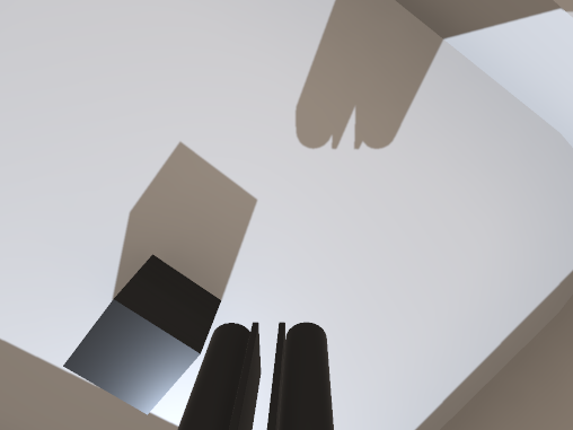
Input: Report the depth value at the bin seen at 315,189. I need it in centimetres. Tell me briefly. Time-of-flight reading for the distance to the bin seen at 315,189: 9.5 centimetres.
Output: The camera is 9.5 centimetres from the bin seen at 315,189.
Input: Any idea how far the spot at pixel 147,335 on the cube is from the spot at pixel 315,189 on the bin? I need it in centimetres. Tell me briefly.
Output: Straight line: 4.9 centimetres.
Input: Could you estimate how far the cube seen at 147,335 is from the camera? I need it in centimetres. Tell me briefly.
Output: Depth: 8.6 centimetres.
